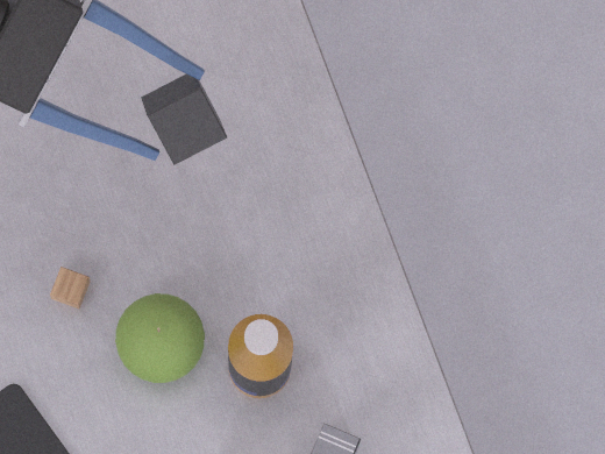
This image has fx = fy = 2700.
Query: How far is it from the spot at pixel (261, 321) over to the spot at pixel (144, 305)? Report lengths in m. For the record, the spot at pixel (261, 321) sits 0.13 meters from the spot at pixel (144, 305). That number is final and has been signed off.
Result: 0.13
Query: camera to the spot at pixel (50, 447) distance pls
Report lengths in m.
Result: 2.14
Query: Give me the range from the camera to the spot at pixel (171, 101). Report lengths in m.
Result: 1.87
